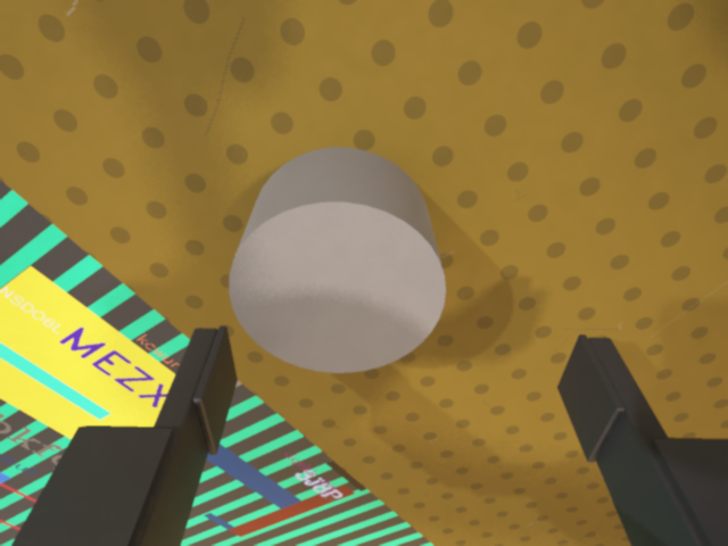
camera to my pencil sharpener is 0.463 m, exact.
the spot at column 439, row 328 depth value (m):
0.136
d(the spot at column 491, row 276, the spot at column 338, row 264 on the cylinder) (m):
0.052
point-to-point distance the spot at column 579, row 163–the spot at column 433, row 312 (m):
0.049
